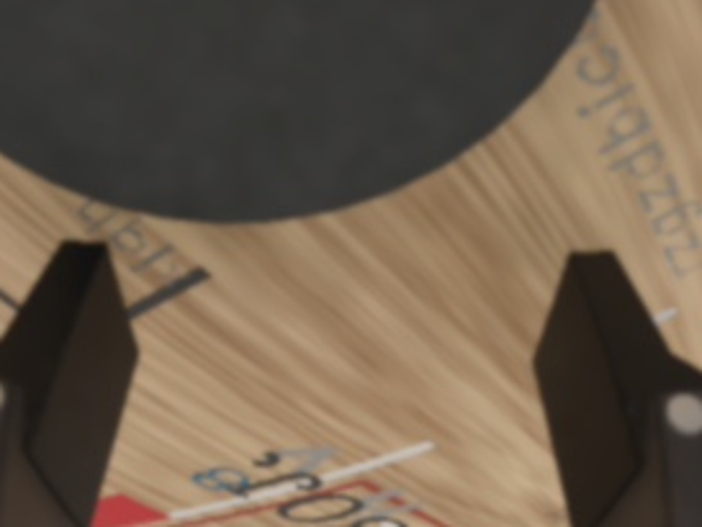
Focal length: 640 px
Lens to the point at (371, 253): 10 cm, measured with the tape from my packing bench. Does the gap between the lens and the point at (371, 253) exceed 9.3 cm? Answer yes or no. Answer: yes
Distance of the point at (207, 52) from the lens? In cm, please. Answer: 7.1
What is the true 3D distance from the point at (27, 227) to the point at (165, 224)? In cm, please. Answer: 2.5
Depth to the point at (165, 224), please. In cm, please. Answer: 9.6
